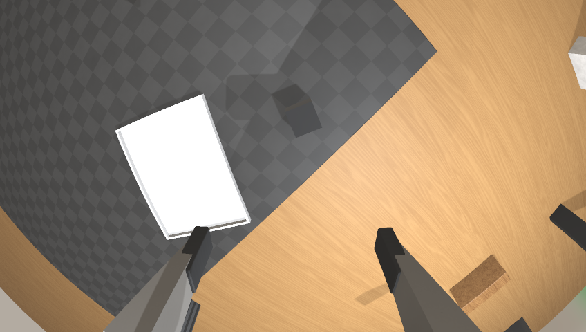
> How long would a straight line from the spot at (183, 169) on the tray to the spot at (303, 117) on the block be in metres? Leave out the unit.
0.233
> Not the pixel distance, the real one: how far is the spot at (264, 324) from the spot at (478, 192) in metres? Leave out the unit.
1.692
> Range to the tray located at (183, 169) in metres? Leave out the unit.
0.456
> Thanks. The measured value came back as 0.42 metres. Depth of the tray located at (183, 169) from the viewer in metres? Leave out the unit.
0.42
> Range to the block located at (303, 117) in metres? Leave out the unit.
0.354
